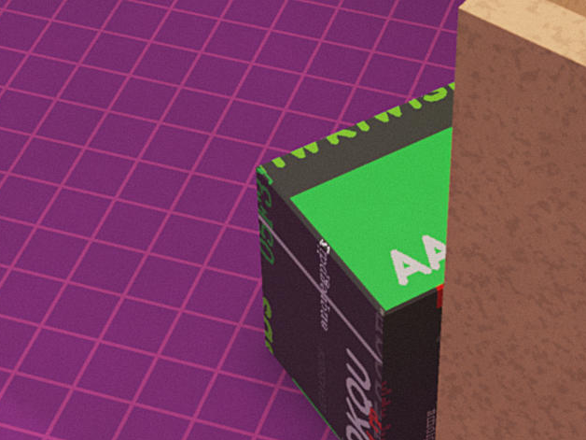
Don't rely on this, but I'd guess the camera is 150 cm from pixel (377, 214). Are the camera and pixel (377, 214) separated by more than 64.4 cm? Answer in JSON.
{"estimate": false}

